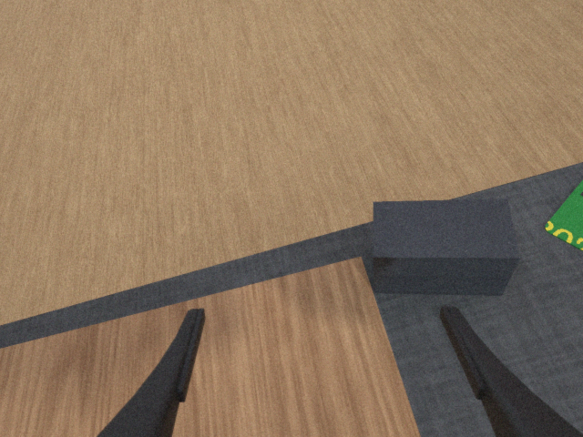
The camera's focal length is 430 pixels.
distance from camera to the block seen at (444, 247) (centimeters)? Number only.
17.3
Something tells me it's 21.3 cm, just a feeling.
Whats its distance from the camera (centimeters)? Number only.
17.3
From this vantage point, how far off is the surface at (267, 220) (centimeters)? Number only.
110
